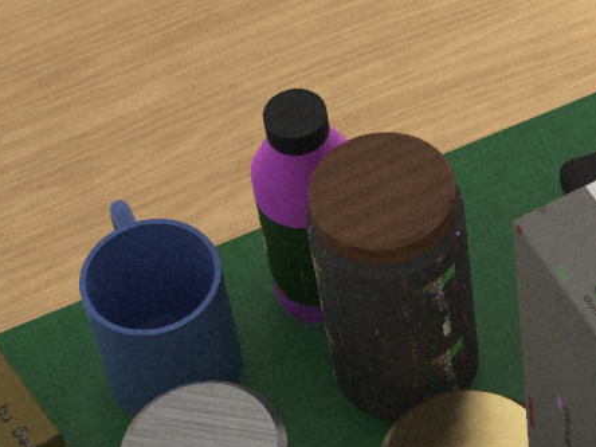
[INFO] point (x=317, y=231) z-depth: 108 centimeters
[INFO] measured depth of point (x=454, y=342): 113 centimeters
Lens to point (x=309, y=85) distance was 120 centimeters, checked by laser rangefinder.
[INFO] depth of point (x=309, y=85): 120 centimeters
